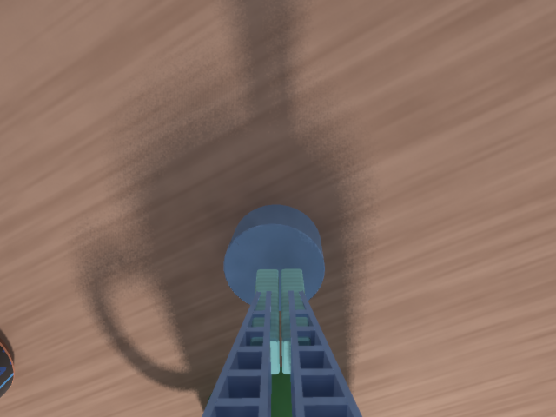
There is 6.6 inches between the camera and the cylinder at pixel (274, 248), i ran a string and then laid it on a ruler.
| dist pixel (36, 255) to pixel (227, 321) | 5.3 inches |
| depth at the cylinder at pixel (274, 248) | 6.6 inches |
